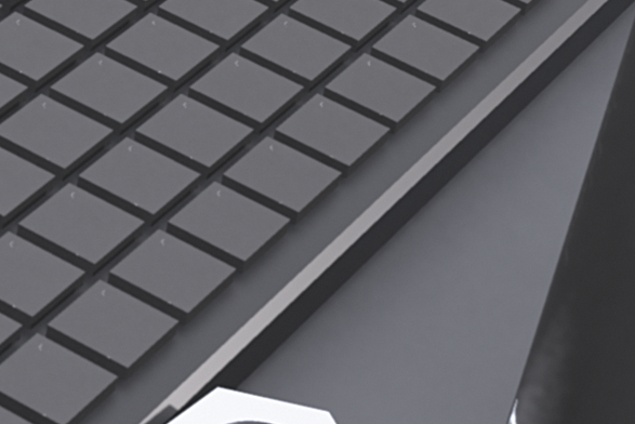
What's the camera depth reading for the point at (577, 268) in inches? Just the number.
13.8
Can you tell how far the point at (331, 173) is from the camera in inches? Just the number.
19.7
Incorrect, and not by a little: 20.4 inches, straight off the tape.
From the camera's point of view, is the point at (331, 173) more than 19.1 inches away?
yes
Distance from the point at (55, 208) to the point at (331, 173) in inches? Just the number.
2.2
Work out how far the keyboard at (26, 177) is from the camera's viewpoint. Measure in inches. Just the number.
19.6
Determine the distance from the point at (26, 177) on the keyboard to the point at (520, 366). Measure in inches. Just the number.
3.9
